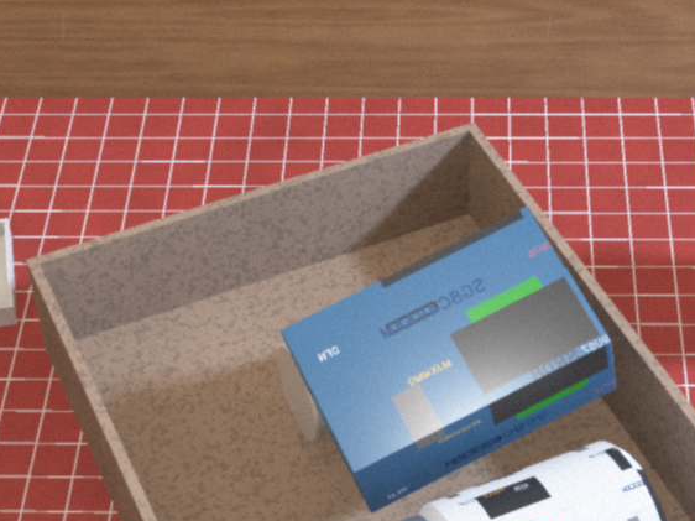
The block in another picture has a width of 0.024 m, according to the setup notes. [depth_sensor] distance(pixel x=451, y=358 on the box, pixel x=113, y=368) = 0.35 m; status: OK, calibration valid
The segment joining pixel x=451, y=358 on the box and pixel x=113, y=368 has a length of 0.35 m.
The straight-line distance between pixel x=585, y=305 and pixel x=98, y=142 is 0.613 m.
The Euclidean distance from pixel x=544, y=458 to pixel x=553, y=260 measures 0.193 m.
